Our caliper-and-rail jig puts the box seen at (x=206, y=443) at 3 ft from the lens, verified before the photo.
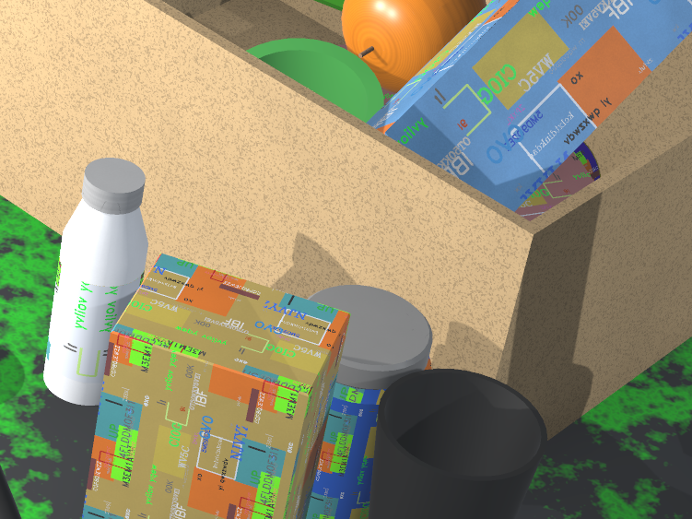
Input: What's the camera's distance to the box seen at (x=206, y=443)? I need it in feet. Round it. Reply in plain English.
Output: It's 3 ft, as stated.
